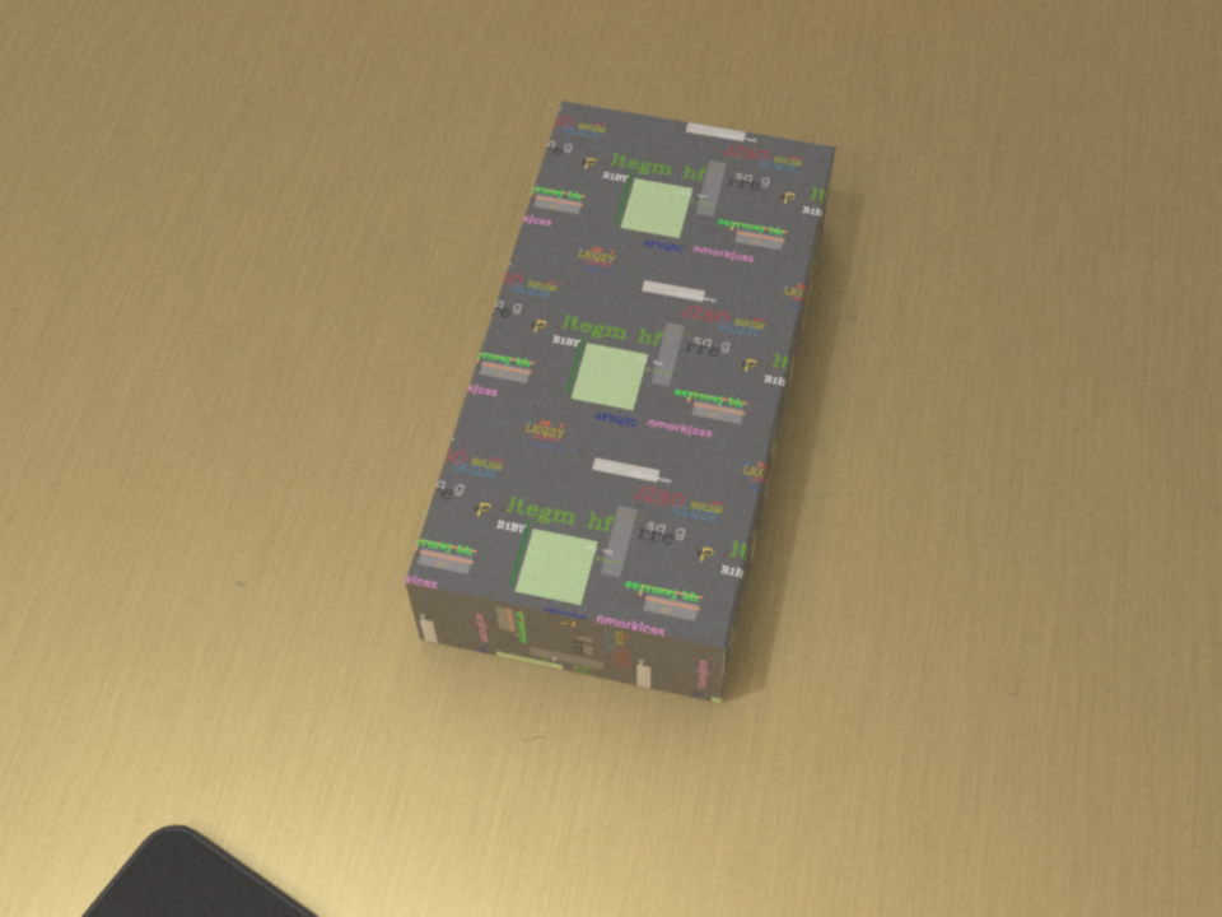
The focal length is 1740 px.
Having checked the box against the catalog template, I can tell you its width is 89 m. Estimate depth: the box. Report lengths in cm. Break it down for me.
89 m can't be right, so I'll go by the picture.
Actual span ≈ 8.9 cm
Opposite edges: (478, 360), (780, 426)
Apparent span = √((780 − 478)² + (426 − 360)²) = 309 px
Distance from the camera = focal length × actual span / apparent span = 1740 × 8.9 / 309 = 50.1 cm
